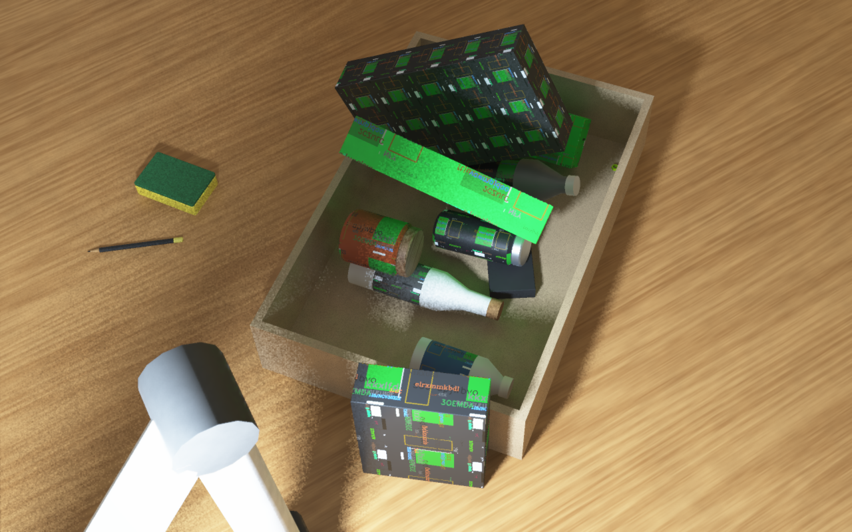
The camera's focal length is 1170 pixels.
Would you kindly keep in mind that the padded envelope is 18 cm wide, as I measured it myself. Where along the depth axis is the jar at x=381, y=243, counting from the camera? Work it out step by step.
Physical size ≈ 7.8 cm
Edges: (373, 269), (388, 217)
Apparent size = √((388 - 373)² + (269 - 217)²) = 54 px
Depth = focal length · physical size / apparent size = 1170 · 7.8 / 54 = 169.0 cm
